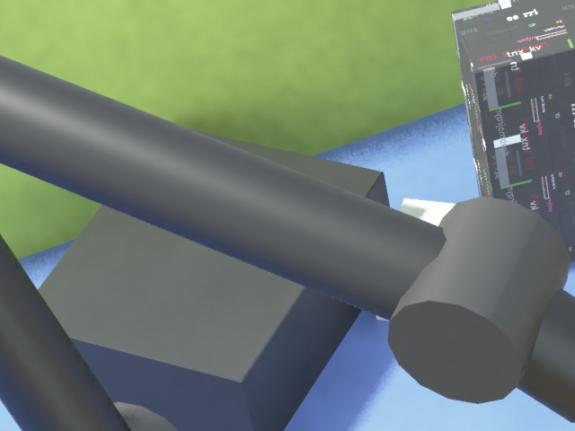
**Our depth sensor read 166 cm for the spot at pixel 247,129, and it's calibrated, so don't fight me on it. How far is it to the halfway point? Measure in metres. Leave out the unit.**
0.83

